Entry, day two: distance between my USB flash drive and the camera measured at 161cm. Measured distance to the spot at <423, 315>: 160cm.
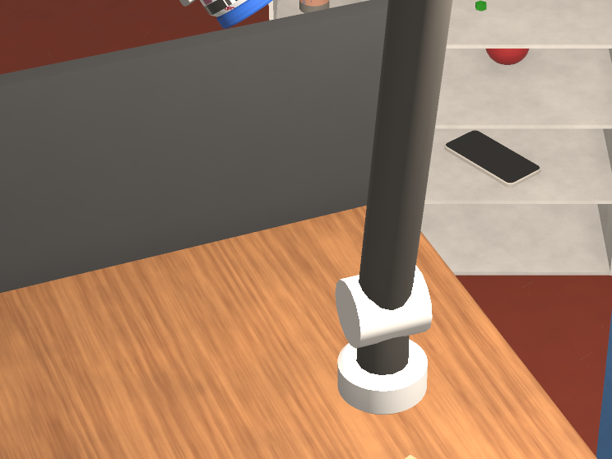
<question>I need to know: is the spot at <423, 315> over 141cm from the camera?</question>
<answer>yes</answer>
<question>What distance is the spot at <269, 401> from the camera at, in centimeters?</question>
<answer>166cm</answer>
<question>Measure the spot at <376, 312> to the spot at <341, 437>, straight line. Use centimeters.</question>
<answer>12cm</answer>
